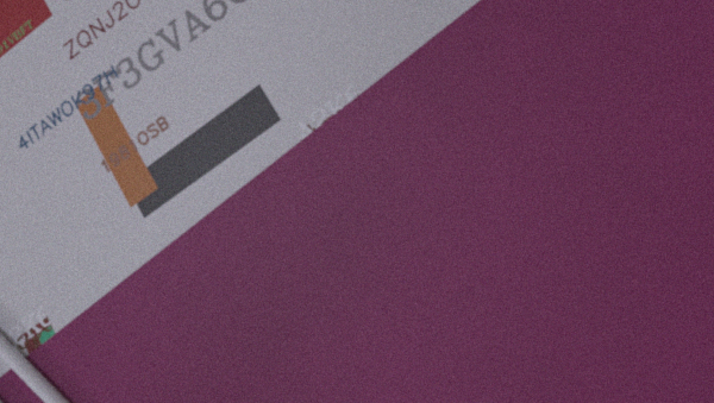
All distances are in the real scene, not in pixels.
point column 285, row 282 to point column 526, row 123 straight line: 0.1 metres
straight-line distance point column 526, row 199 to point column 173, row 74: 0.14 metres
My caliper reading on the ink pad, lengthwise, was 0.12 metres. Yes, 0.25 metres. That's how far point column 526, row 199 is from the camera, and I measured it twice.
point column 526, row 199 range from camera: 0.25 metres
